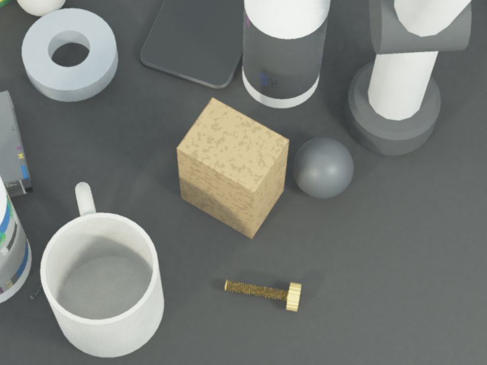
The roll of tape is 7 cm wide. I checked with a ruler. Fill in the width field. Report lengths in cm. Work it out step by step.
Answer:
True span = 7.0 cm (given)
Answer: 7.0 cm
